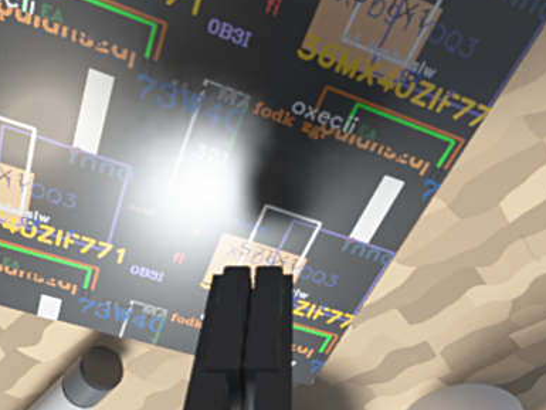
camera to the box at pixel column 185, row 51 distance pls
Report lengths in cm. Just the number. 10.9
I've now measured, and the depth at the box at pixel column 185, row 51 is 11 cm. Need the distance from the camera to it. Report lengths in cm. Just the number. 11
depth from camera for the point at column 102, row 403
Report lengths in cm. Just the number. 22.2
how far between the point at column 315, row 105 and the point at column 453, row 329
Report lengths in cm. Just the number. 11.8
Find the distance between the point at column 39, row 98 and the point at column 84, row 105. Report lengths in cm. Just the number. 1
